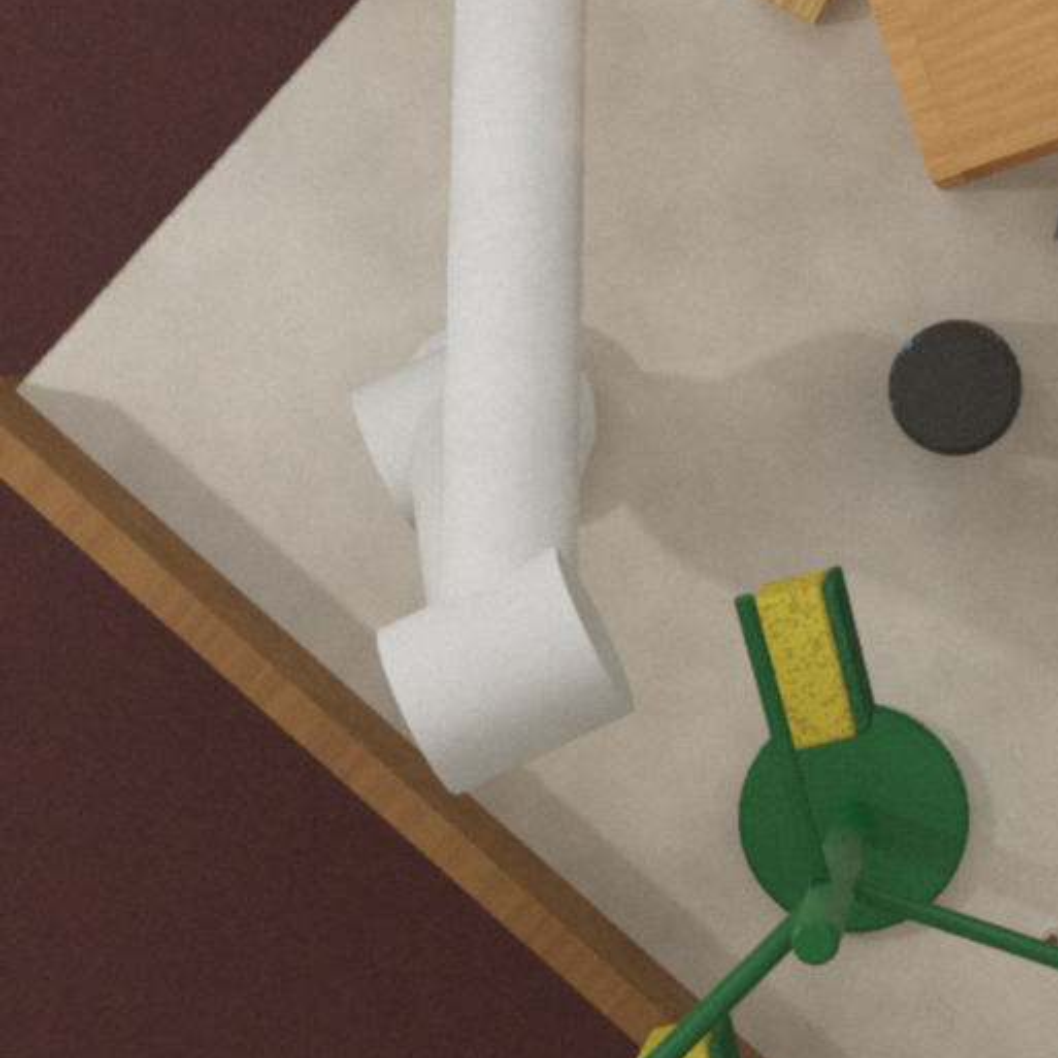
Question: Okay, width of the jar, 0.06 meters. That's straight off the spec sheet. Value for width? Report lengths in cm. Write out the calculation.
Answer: True size = 6.0 cm (given)
There's nothing to calculate: the width is 6.0 cm.
